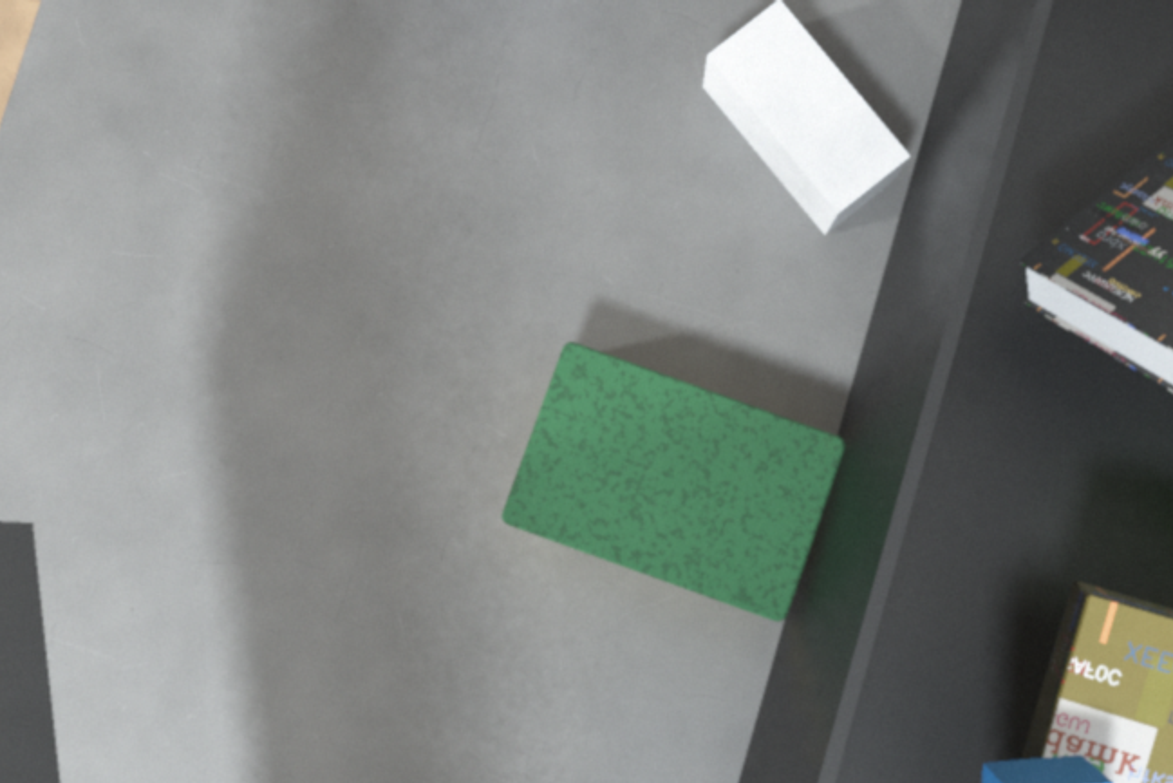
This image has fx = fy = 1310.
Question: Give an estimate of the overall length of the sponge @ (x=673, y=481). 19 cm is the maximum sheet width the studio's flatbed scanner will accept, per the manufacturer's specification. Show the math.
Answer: Distance from the camera ~ 48.9 cm
Endpoints: (531, 430), (814, 531)
Size in the image = sqrt((814 - 531)**2 + (531 - 430)**2) = 300 px
Real size = distance from the camera * size in the image / focal length = 48.9 * 300 / 1310 = 11.2 cm
